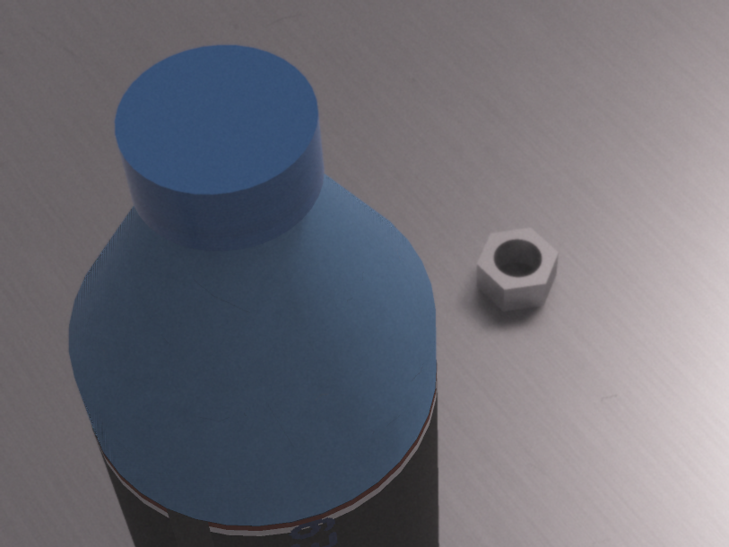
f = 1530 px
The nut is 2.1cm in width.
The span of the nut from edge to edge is 2.1cm.
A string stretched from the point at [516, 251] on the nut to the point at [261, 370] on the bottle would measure 18.5cm.
